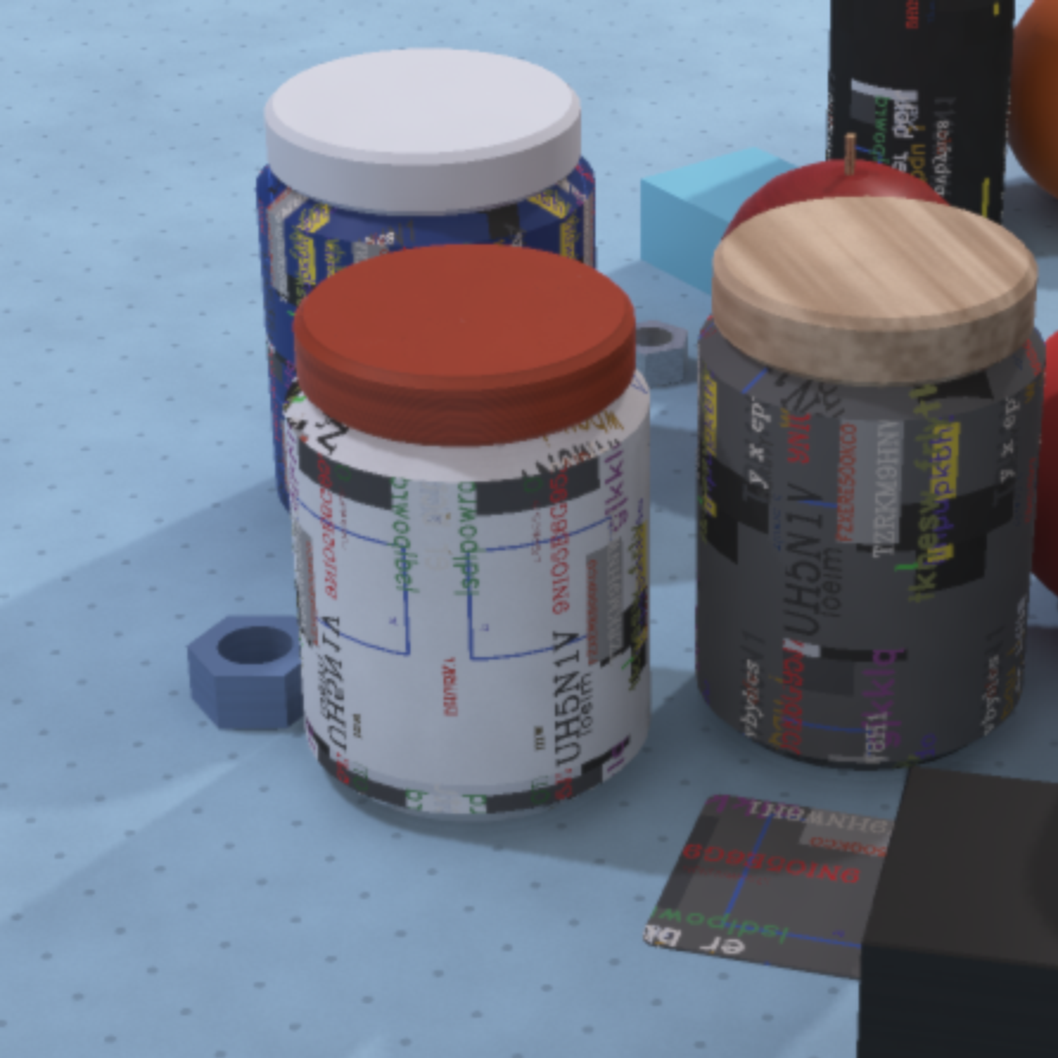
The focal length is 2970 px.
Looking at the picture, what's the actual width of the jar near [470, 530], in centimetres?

around 7.1cm

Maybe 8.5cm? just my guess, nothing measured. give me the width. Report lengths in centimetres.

around 7.1cm

